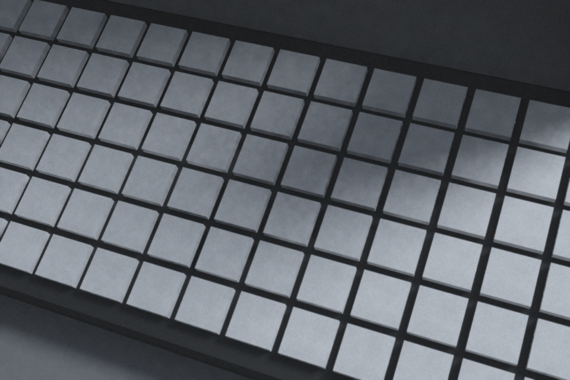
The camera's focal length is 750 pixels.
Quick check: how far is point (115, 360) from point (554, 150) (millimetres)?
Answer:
173 mm
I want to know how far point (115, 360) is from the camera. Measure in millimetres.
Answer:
271 mm
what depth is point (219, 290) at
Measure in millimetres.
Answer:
257 mm
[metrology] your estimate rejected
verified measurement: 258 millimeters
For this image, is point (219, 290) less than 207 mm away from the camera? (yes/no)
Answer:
no
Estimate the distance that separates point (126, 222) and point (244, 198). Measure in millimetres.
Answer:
45 mm
